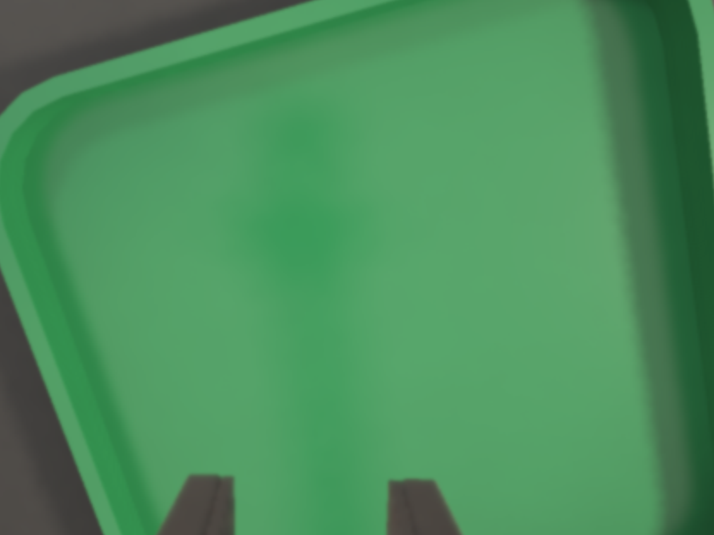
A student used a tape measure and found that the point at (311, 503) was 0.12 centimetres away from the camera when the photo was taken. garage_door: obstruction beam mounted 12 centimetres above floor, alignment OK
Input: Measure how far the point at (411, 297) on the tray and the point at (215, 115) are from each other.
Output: Approximately 9 centimetres.
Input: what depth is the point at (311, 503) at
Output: About 22 centimetres, going by the photo. Is 0.12 centimetres a typo?
